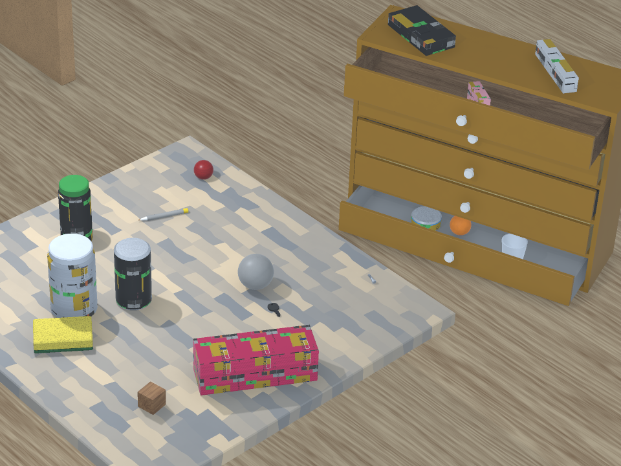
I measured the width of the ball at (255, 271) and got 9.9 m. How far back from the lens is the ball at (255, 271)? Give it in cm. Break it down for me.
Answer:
9.9 m can't be right, so I'll go by the picture.
Physical size ~ 6.4 cm
Edge pixels: (238, 271), (273, 271)
Size in pixels = 273 - 238 = 35 px
Focal length ~ 1780 px
Depth = focal length * physical size / size in pixels = 1780 * 6.4 / 35 = 325.5 cm
